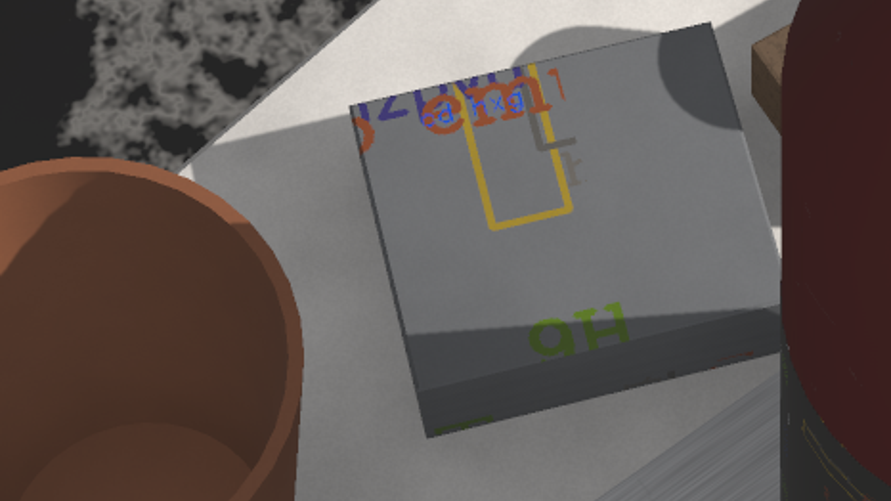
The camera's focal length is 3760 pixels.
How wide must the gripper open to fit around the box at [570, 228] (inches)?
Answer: The box at [570, 228]: about 3.2 in.
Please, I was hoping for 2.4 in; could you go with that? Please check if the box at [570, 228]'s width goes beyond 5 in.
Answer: Nope.
